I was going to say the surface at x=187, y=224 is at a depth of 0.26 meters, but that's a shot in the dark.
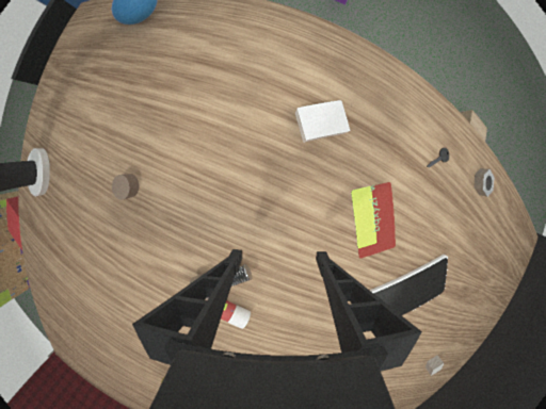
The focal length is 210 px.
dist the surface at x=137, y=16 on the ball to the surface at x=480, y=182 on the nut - 0.544 meters.
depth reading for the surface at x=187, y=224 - 0.226 meters.
